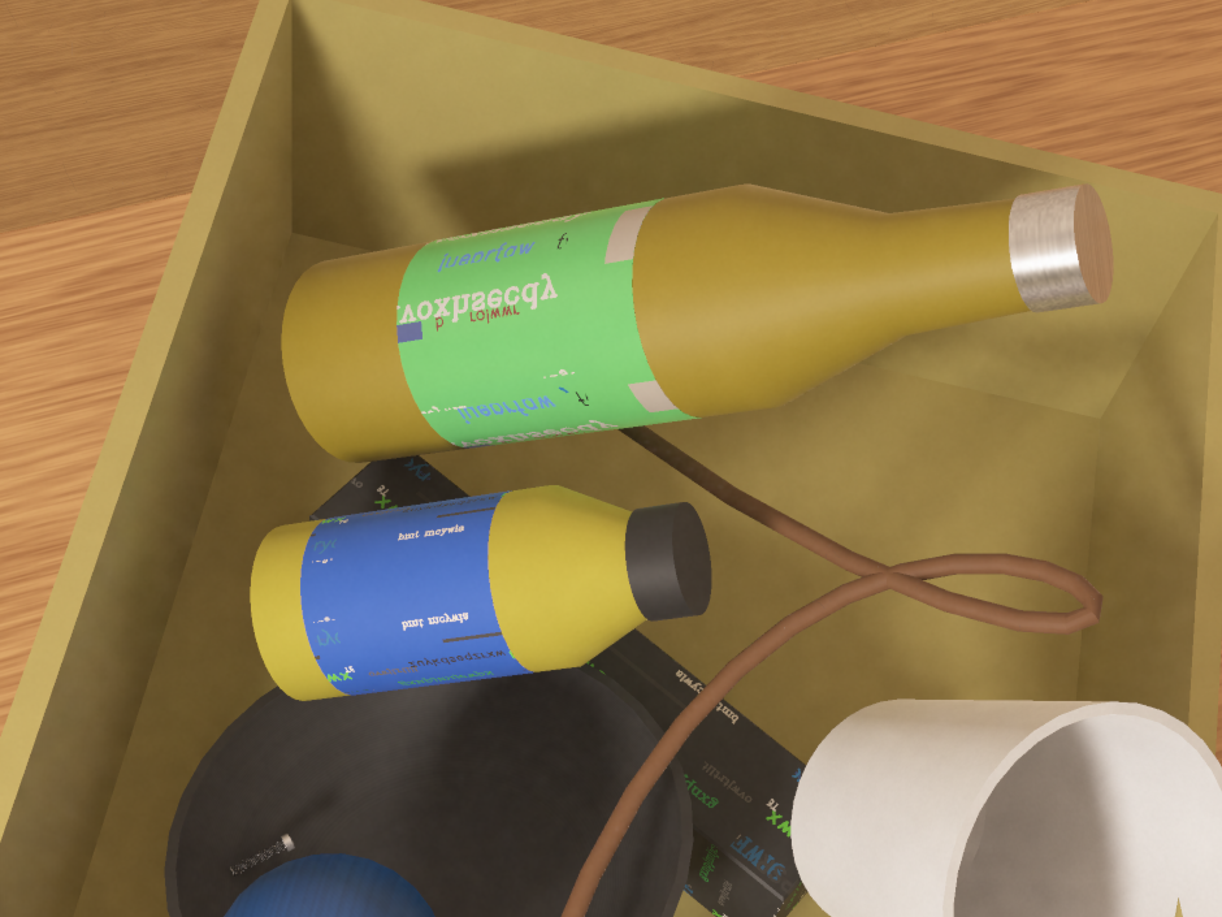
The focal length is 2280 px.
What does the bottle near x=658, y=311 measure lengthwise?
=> 23.6 centimeters
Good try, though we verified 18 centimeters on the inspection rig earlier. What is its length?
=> 18 centimeters
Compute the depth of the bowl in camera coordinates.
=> 49.4 centimeters
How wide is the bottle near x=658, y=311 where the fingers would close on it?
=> 4.5 centimeters
